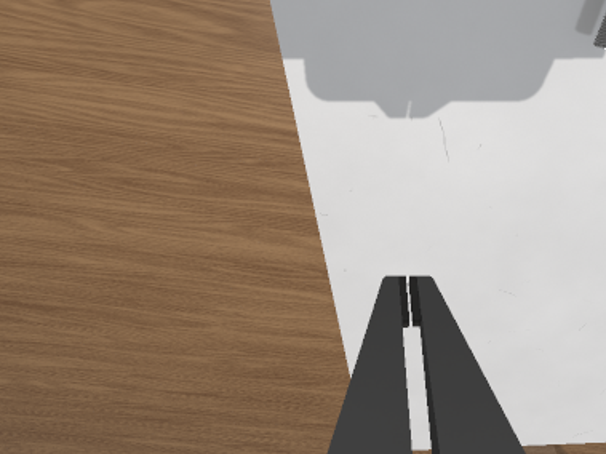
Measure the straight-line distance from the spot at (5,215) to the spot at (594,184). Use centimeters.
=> 139.5
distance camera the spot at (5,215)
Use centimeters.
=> 130
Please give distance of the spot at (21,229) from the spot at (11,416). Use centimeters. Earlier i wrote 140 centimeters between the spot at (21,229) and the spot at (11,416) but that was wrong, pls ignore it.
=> 99
